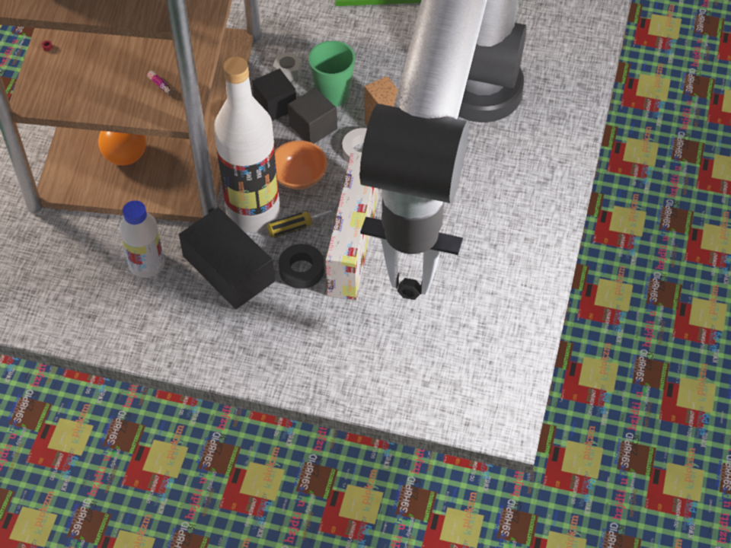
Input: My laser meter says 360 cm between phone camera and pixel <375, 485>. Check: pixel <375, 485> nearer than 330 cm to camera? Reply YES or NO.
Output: NO.
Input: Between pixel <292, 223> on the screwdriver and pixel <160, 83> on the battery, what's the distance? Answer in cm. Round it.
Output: 35 cm.
